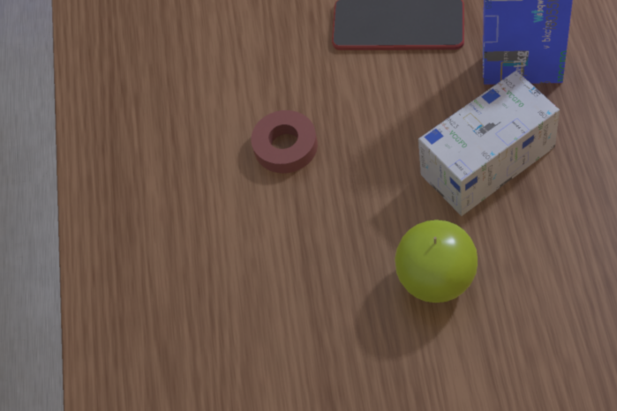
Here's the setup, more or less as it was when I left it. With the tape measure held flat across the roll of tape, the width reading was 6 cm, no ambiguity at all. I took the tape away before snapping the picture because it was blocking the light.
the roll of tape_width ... 6 cm
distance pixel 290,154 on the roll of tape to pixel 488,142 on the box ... 19 cm
